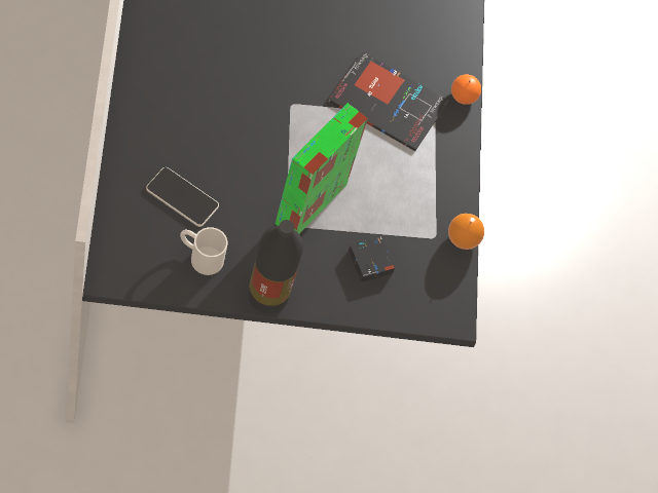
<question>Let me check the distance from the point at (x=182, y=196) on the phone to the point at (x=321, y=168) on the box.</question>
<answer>1.2 ft</answer>
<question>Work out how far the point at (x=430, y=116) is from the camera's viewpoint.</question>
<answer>13.4 ft</answer>
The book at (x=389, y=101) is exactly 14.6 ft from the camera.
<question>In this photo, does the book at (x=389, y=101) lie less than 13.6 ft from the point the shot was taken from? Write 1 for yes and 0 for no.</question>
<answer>0</answer>
